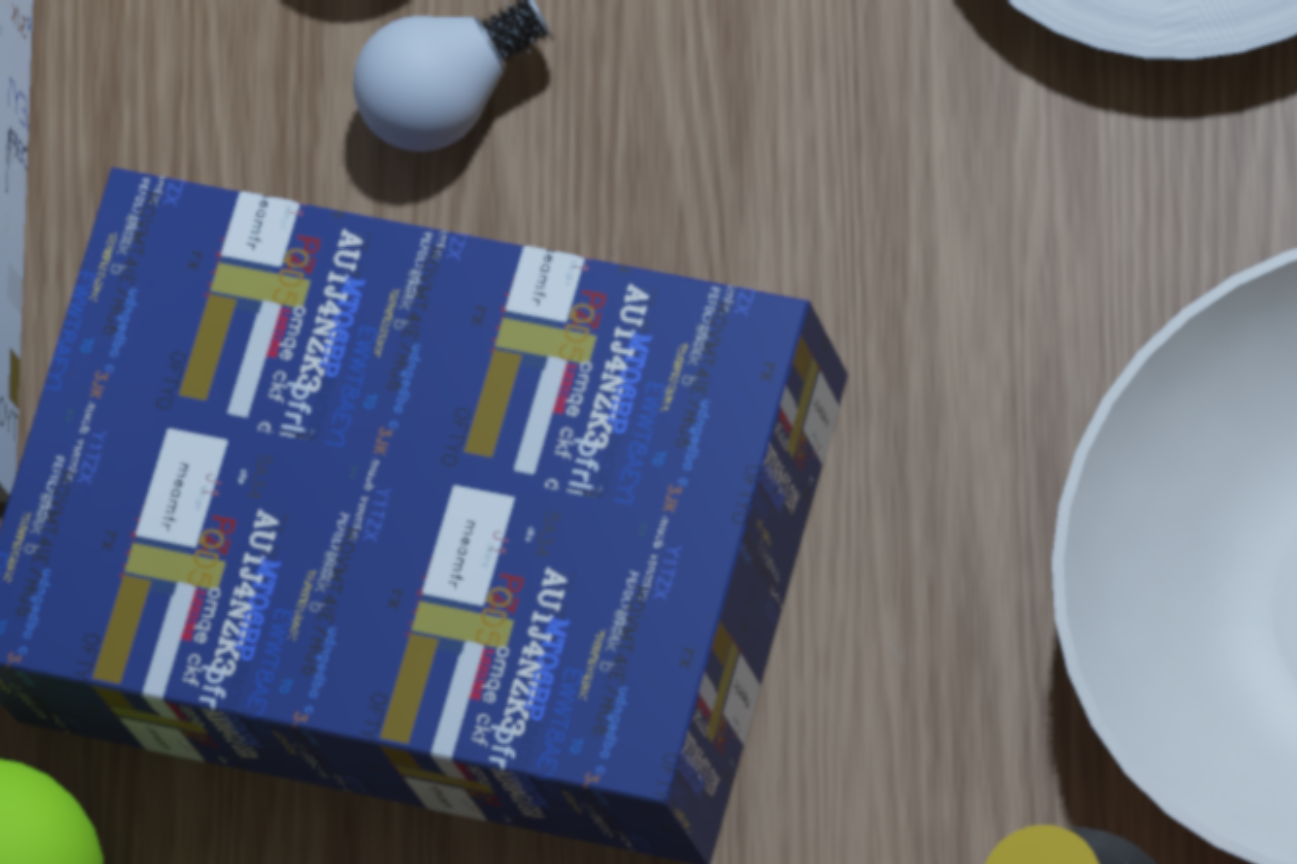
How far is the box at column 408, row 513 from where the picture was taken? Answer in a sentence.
The range from the camera to the box at column 408, row 513 is 7.1 feet.
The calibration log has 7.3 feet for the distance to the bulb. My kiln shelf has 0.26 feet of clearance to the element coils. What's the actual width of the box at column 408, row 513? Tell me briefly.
The box at column 408, row 513 measures 0.7 feet across.
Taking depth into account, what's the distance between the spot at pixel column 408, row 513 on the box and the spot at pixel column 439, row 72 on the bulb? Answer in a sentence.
The segment joining the spot at pixel column 408, row 513 on the box and the spot at pixel column 439, row 72 on the bulb has a length of 0.5 feet.
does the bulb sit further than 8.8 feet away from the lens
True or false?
False.
